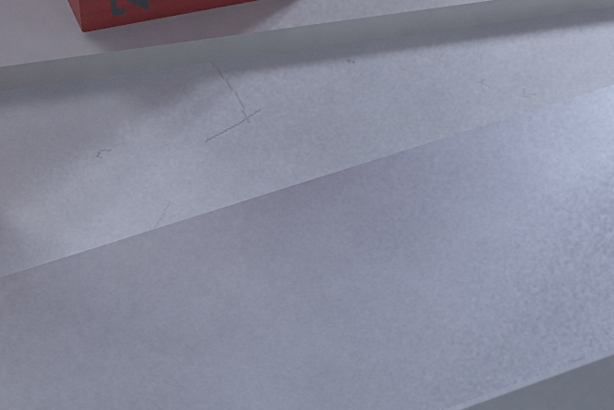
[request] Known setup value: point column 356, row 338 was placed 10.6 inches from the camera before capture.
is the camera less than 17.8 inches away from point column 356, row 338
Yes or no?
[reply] yes
